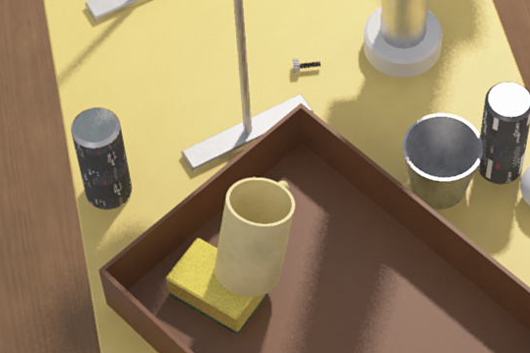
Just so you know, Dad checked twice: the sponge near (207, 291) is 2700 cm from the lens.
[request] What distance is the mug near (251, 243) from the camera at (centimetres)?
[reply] 164 cm.
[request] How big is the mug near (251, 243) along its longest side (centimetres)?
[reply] 12 cm.
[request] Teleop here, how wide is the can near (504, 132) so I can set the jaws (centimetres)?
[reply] 5 cm.
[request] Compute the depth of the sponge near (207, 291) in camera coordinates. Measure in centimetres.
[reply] About 171 cm, going by the photo. Is 2700 cm a typo?
